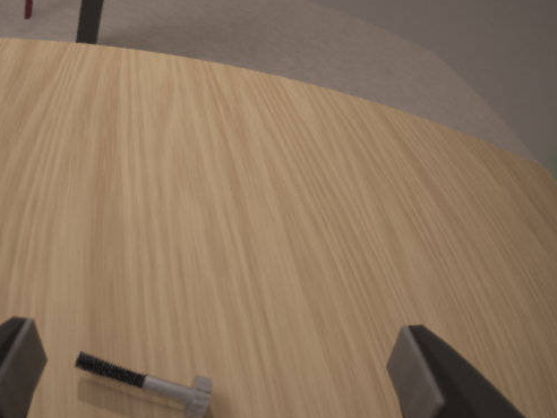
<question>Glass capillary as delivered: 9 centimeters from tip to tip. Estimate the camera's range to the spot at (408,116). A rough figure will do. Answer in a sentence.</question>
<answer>It's about 50 centimeters away.</answer>
